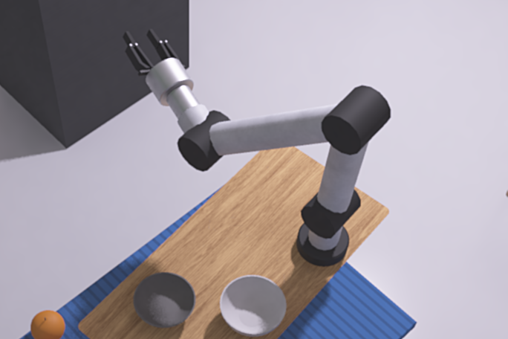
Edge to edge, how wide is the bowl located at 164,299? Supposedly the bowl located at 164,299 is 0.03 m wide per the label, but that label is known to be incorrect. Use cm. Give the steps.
Depth ≈ 182.4 cm
Opposite edges: (143, 320), (185, 279)
Size in the image = √((185 − 143)² + (320 − 279)²) = 59 px
Focal length ≈ 860 px
Real size = depth × size in the image ÷ focal length = 182.4 × 59 ÷ 860 = 12.5 cm
